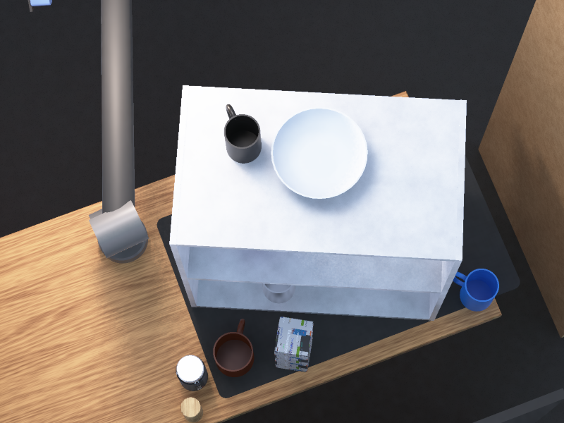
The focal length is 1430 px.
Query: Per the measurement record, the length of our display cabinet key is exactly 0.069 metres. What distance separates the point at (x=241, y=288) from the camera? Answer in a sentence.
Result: It's roughly 3.11 metres from the lens.
